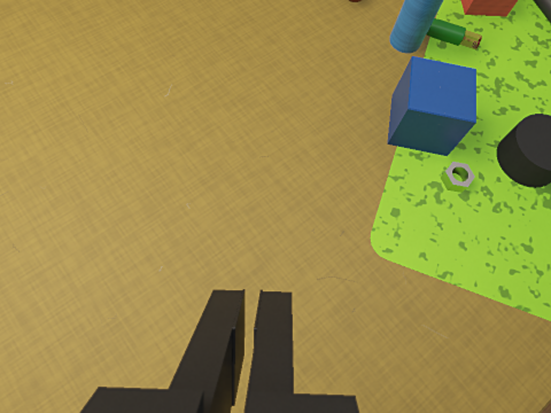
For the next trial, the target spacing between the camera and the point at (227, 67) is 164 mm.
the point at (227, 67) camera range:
360 mm
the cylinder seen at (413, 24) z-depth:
351 mm
